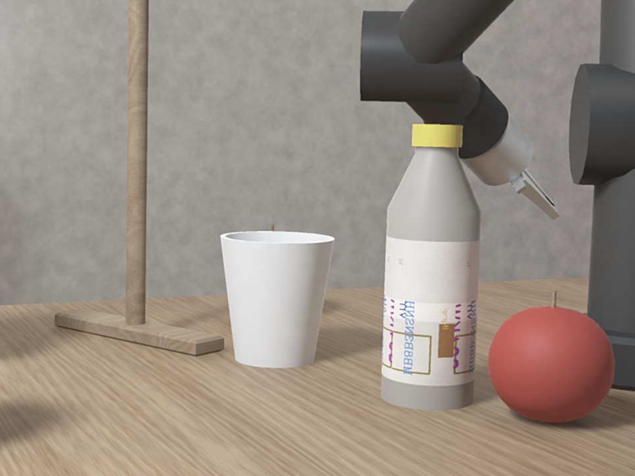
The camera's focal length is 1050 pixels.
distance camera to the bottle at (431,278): 61.8 cm
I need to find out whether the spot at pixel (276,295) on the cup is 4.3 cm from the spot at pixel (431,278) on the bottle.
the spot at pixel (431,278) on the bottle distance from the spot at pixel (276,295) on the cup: 13.5 cm
